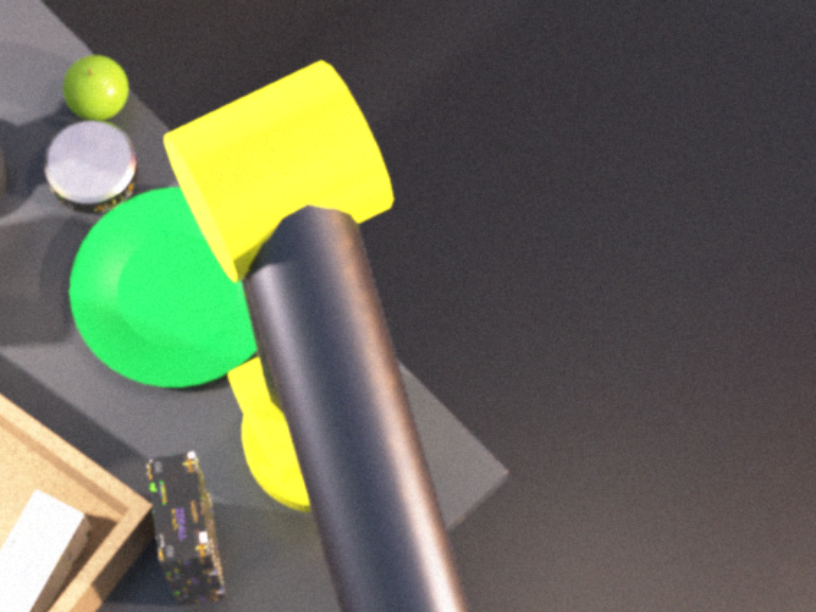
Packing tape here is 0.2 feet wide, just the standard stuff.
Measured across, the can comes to 0.3 feet.
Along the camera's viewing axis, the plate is 6.5 feet out.
